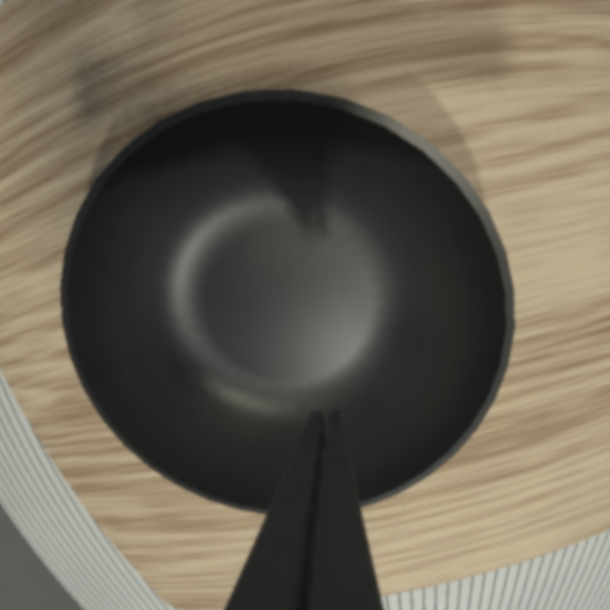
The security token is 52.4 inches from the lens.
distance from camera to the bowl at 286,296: 6.3 inches
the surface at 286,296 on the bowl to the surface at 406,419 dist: 2.6 inches
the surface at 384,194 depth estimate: 5.3 inches
